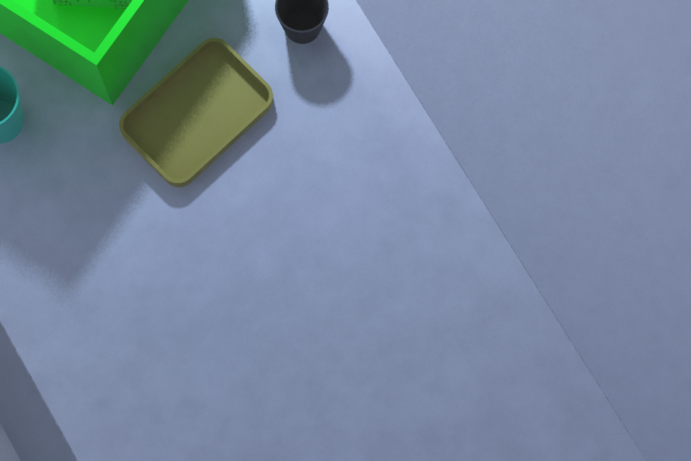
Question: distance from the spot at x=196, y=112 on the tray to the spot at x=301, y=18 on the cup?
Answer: 20 cm.

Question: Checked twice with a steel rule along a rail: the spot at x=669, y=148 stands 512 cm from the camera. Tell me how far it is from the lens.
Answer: 512 cm.

